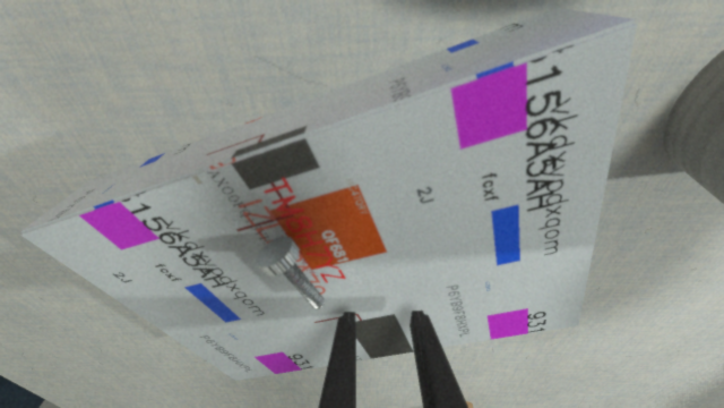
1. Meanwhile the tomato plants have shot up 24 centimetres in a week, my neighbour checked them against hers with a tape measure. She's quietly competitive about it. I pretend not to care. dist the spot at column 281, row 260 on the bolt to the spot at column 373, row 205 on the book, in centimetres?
4
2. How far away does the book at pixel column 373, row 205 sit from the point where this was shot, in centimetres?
10
